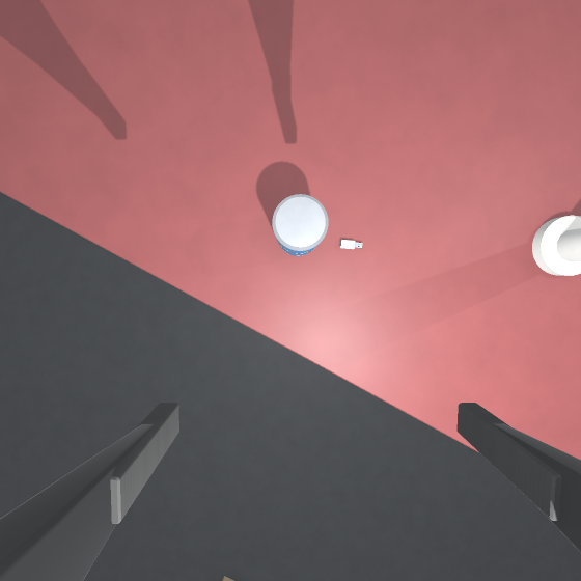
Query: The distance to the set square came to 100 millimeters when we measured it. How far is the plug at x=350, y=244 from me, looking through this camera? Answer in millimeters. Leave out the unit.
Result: 470
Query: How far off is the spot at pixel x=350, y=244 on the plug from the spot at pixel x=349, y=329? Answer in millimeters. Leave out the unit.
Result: 133
